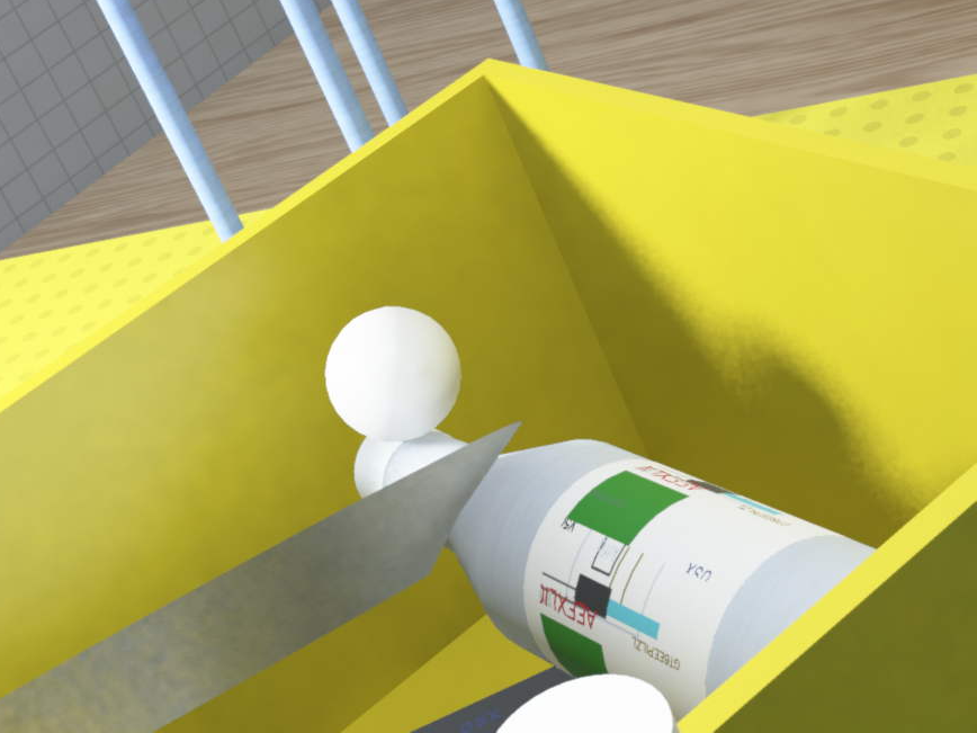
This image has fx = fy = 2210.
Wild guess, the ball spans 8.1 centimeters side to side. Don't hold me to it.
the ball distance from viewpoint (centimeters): 63.2
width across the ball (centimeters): 3.9
